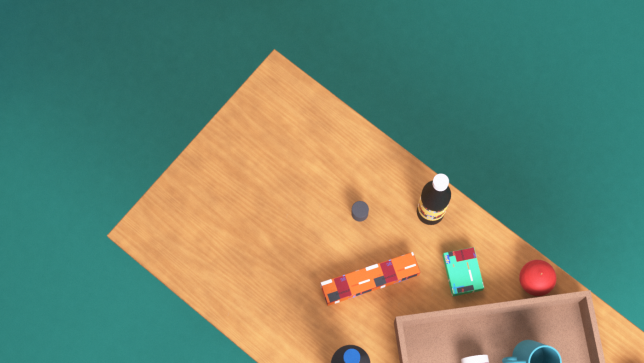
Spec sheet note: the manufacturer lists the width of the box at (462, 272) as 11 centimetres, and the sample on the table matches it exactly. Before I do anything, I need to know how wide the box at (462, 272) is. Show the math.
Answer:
Physical span = 11.0 cm, as given
There's nothing to calculate: the width is 11.0 cm.
